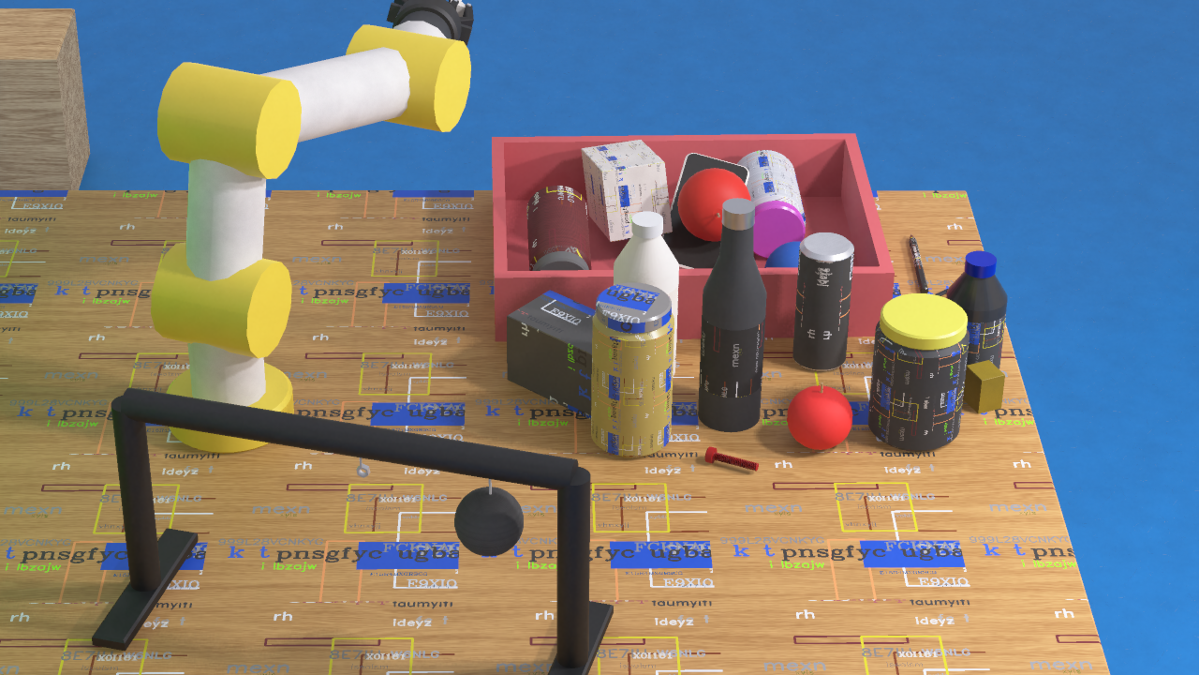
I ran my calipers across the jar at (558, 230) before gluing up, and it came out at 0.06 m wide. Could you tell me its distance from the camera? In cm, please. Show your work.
True size = 6.0 cm, as given
Endpoints: (527, 229), (587, 227)
Apparent size = sqrt((587 - 527)**2 + (229 - 227)**2) = 60 px
Focal length ~ 2530 px
Depth = focal length * true size / apparent size = 2530 * 6.0 / 60 = 253.0 cm
